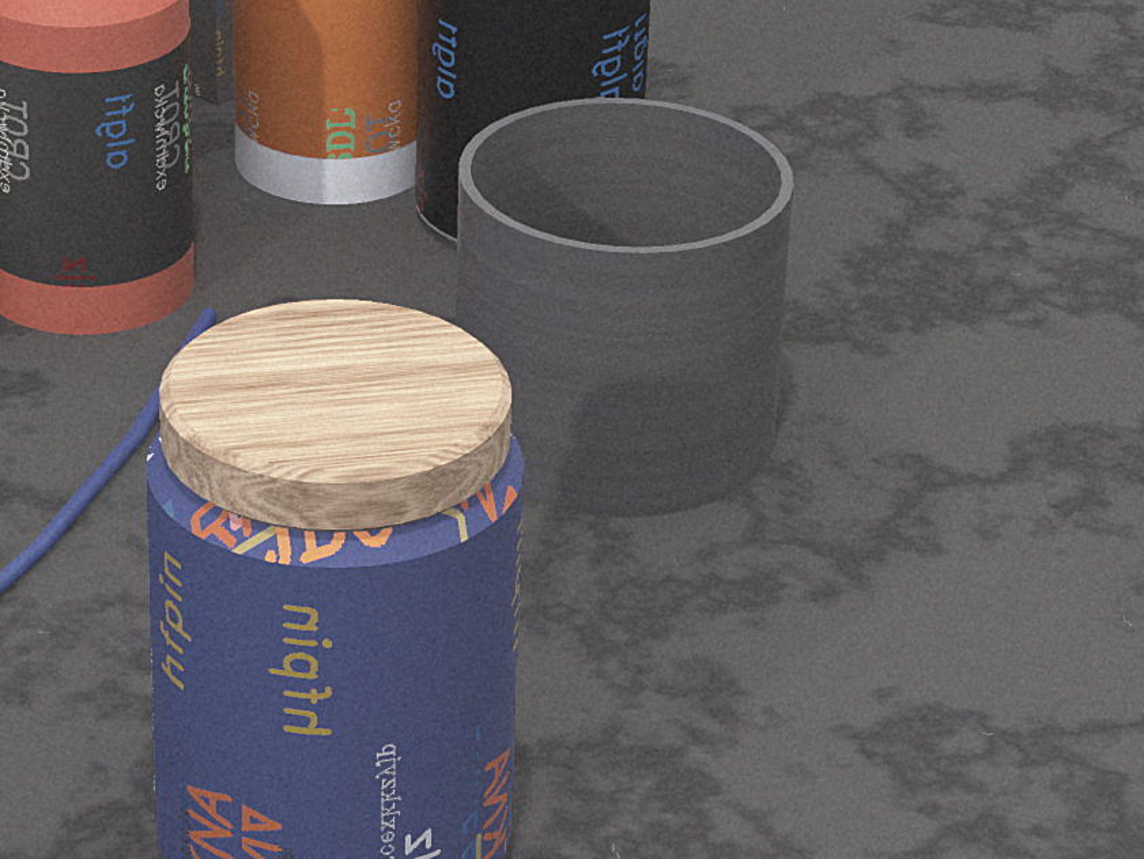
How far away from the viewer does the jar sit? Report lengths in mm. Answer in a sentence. Its depth is about 728 mm.
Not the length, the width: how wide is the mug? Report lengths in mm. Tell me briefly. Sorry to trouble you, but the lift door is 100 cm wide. Just about 84 mm.
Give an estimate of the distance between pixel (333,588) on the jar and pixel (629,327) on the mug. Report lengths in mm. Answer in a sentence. The distance is about 192 mm.
